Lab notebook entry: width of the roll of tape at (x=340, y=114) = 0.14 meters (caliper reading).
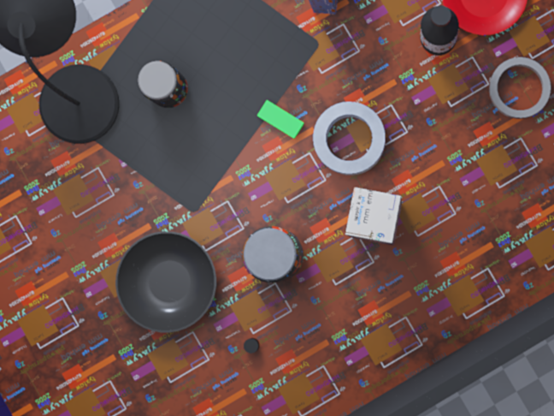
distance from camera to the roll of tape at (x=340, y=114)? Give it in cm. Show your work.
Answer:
Real size = 14.0 cm (as stated)
Edges: (317, 154), (381, 122)
Size in the image = sqrt((381 - 317)^2 + (154 - 122)^2) = 72 px
Focal length: about 1580 px
Depth = focal length * real size / size in the image = 1580 * 14.0 / 72 = 307.2 cm
